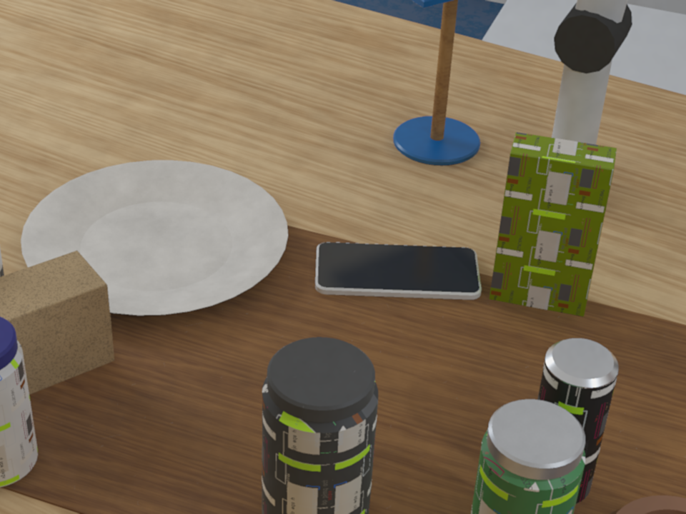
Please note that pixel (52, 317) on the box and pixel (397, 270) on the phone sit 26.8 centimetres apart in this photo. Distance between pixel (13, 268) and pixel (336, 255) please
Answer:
24.4 centimetres.
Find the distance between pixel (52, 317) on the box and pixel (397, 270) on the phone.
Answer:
26.8 centimetres.
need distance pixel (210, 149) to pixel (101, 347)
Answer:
29 centimetres.
